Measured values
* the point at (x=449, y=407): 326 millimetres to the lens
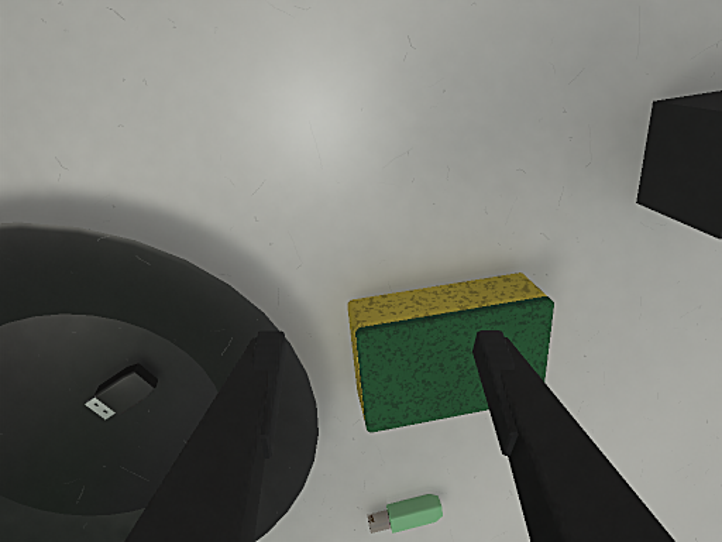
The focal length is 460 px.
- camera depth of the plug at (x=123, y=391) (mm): 307
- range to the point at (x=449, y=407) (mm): 326
